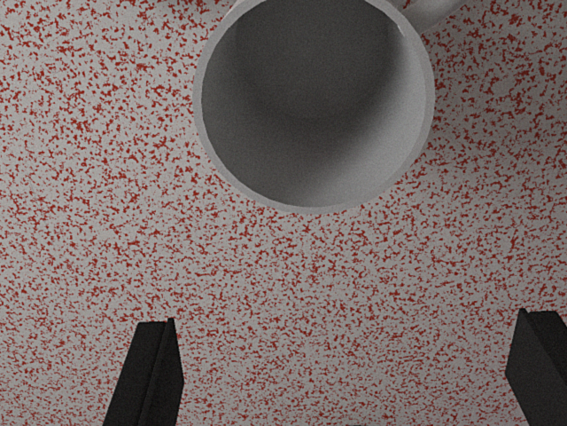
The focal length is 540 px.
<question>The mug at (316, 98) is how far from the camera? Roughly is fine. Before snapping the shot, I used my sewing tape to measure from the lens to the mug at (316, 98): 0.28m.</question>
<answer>0.28m</answer>
